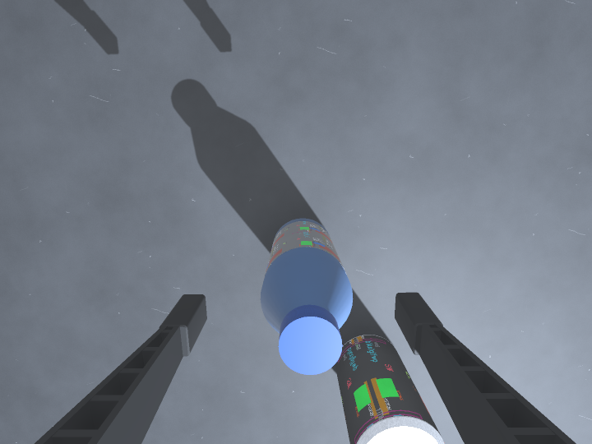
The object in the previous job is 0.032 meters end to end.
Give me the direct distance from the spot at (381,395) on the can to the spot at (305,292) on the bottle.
0.137 meters

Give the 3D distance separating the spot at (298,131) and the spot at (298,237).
0.113 meters

